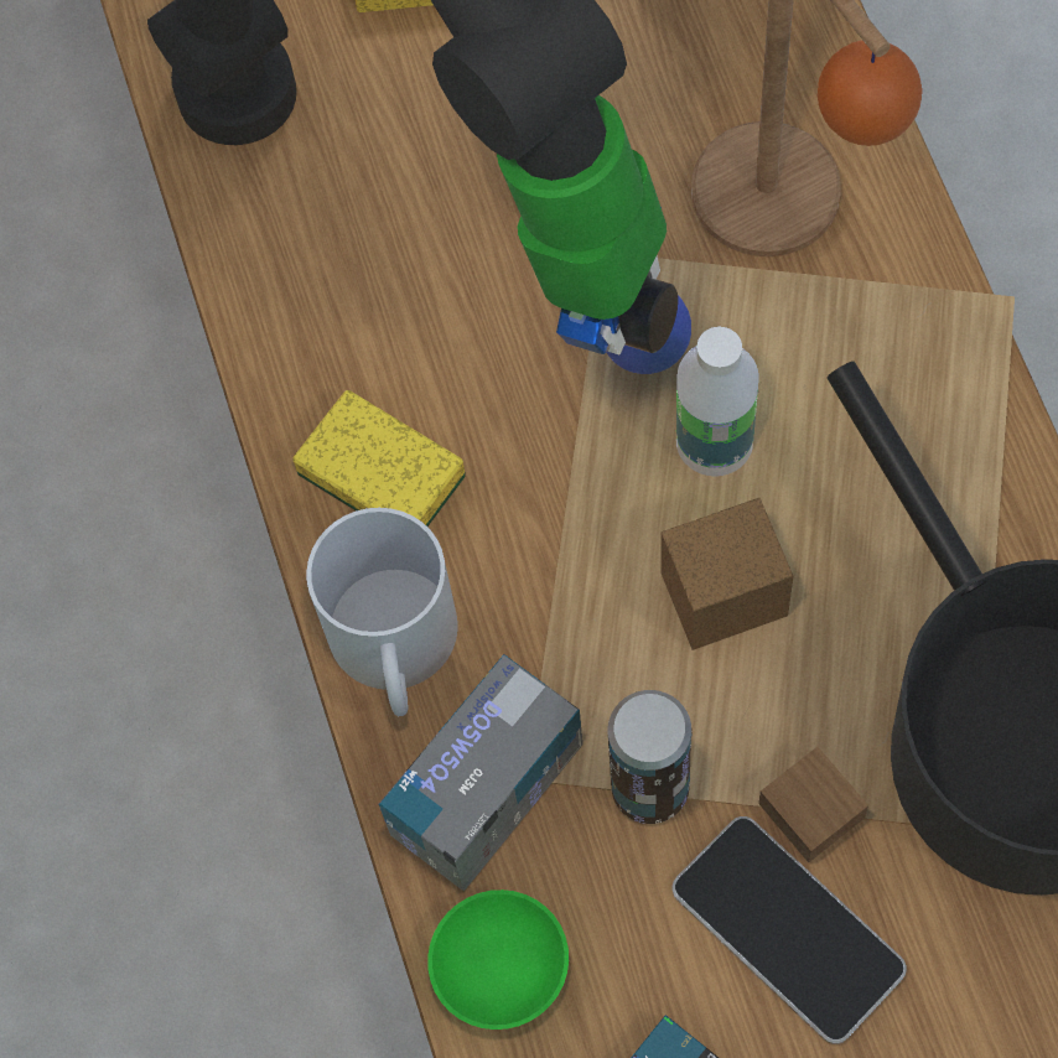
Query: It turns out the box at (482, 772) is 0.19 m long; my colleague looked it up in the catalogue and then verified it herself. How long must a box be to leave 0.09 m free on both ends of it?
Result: 0.37 m
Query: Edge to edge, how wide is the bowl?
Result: approximately 0.13 m
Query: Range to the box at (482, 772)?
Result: approximately 2.16 m
